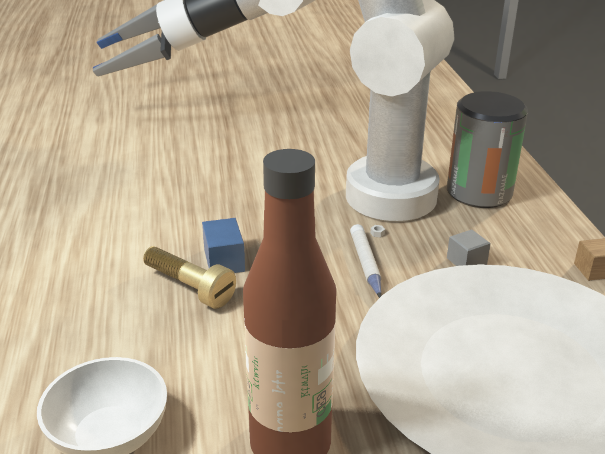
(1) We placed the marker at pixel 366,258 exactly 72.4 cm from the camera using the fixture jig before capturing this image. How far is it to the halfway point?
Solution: That would be 36.2 cm.
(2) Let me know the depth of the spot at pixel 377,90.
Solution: 73.8 cm.
